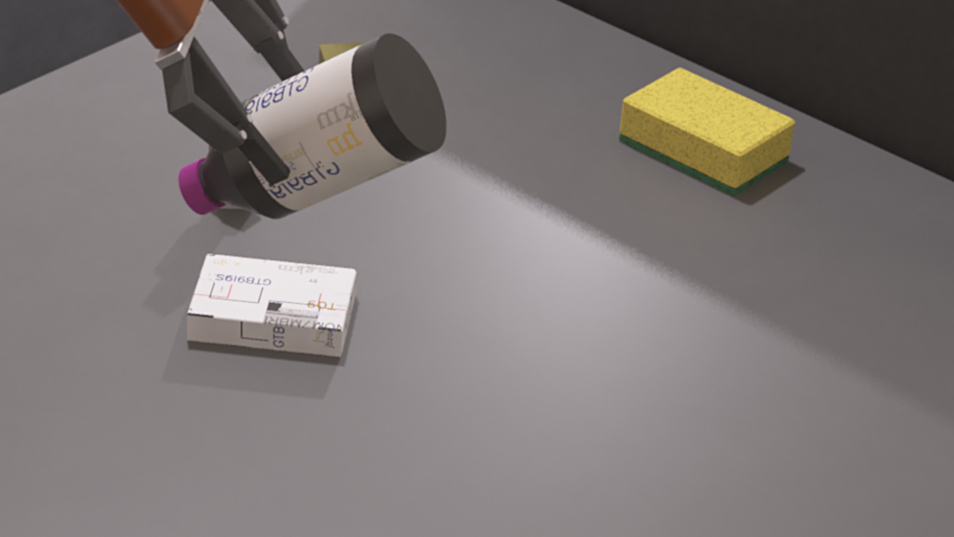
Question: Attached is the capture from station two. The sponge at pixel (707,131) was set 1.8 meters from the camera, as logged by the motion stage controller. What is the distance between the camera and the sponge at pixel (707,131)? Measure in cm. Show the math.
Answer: Distance ≈ 180.0 cm, as given
Answer: 180.0 cm
